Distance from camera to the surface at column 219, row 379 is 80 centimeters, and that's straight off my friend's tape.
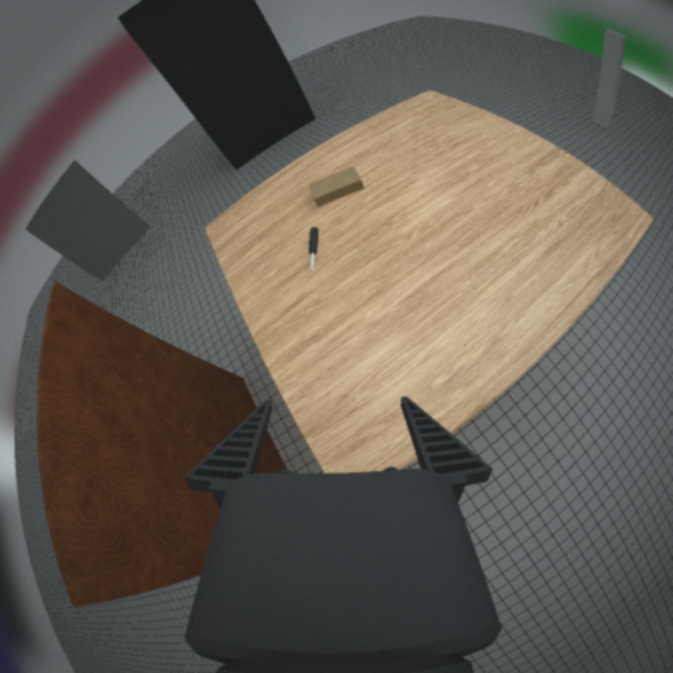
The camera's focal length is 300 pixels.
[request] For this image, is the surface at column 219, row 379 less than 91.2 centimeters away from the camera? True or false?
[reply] true
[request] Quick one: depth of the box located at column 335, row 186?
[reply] 39 centimeters
